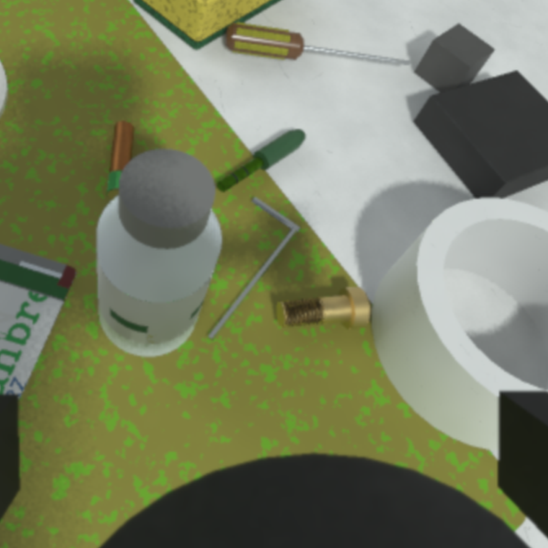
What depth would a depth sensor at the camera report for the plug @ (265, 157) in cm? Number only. 29.8
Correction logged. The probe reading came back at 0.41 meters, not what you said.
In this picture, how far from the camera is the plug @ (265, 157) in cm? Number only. 41
